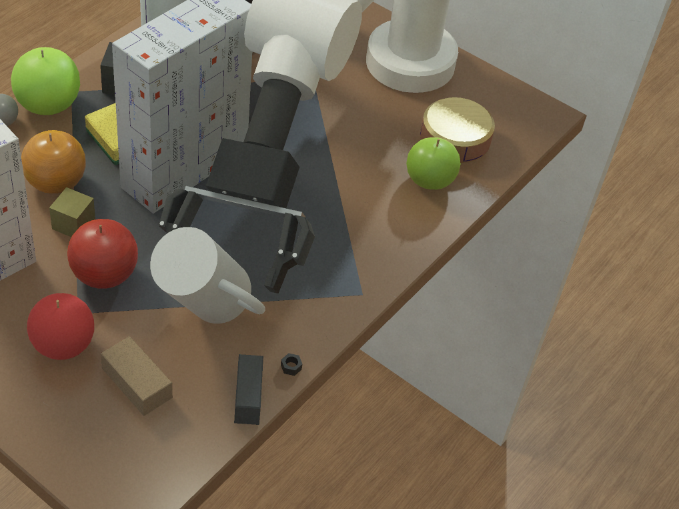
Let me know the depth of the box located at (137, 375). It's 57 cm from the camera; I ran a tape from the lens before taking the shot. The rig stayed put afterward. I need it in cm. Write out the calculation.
Distance from the camera ≈ 57.0 cm (your figure)
No estimate is needed, so the answer is 57.0 cm.
